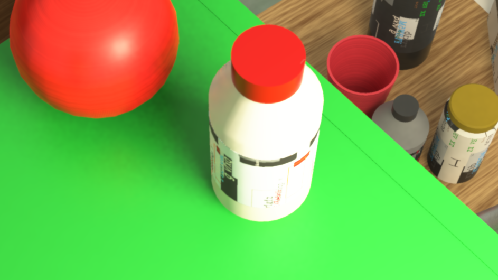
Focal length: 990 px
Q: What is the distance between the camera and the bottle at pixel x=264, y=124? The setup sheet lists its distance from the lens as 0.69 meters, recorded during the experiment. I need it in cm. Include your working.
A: Depth ≈ 69.0 cm (given)
So the depth is 69.0 cm.
